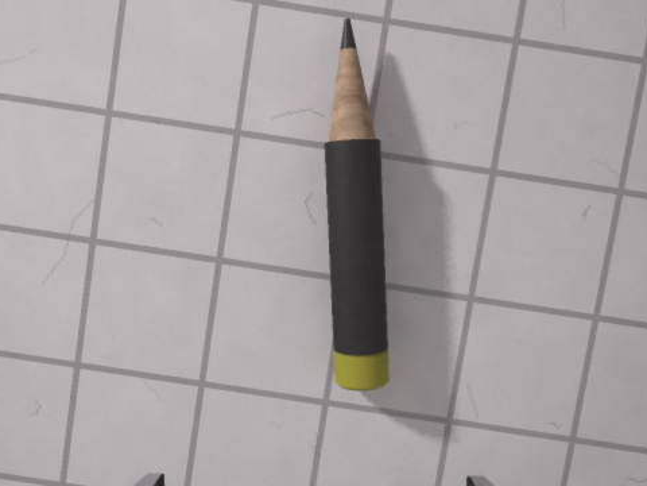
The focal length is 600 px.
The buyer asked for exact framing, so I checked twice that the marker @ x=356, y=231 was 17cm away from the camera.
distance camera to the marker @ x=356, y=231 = 17cm
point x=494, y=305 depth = 19cm
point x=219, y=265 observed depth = 19cm
